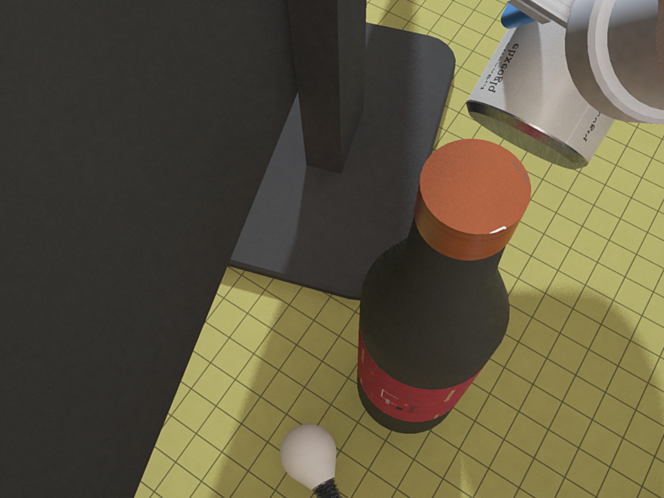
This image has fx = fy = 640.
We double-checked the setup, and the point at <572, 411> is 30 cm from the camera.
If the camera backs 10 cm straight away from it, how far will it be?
That would be 40 cm.
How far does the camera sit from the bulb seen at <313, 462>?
27.1 cm from the camera.
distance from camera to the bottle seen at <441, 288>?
The camera is 16.4 cm from the bottle seen at <441, 288>.
